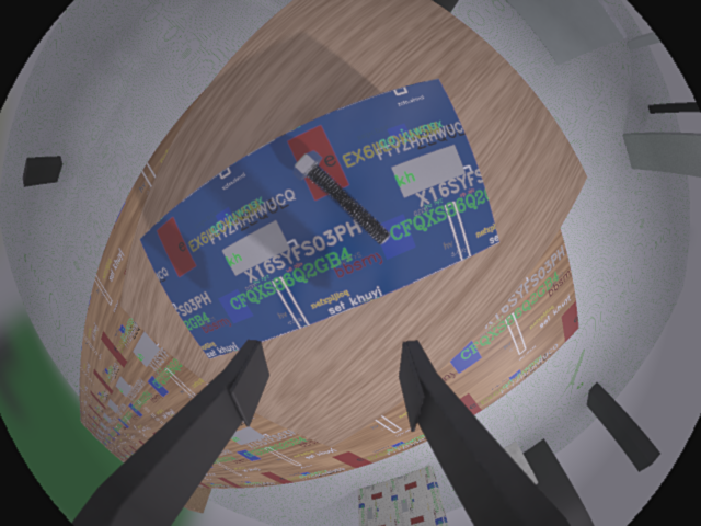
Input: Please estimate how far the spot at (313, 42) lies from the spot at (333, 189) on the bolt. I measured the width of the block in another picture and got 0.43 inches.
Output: 6.4 inches
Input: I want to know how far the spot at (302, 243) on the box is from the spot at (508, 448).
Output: 97.7 inches
